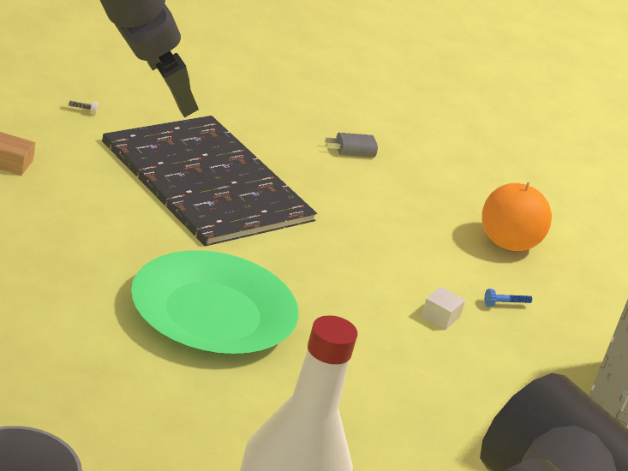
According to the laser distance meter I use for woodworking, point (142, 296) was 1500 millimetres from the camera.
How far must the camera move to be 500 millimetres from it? 1000 millimetres.
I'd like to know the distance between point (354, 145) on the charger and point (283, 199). About 164 millimetres.
